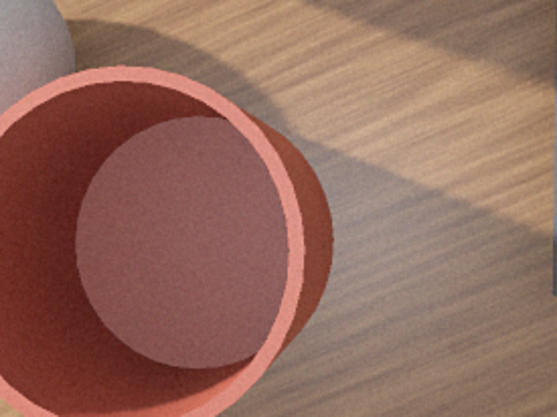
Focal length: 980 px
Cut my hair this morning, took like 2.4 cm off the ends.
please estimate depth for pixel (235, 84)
approx. 27.3 cm

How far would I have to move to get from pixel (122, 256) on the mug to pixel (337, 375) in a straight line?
approx. 6.7 cm

